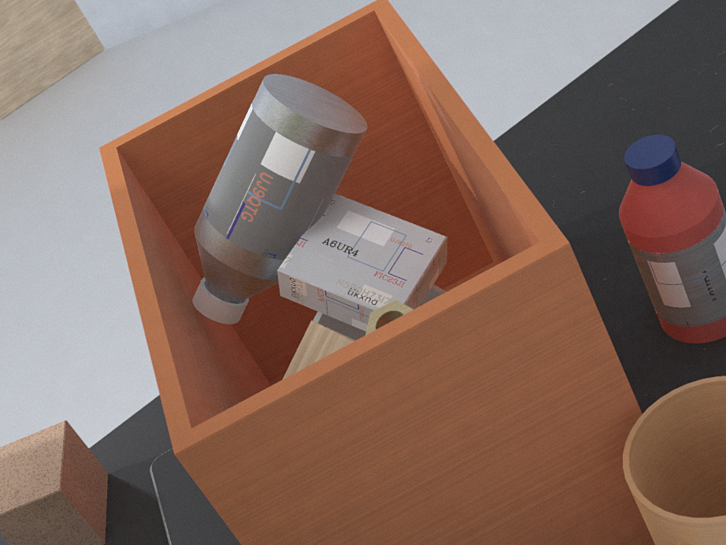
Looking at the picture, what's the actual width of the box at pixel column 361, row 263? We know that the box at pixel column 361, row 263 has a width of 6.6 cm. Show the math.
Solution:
Physical size = 6.6 cm (your figure)
There's nothing to calculate: the width is 6.6 cm.
